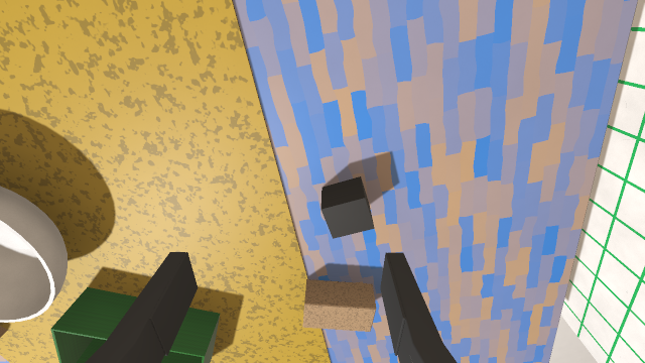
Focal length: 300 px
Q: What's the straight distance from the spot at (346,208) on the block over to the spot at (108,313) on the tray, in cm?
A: 26
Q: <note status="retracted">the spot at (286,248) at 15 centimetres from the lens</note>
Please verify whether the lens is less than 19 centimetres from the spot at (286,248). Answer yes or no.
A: no
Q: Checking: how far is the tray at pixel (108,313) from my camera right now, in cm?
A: 28
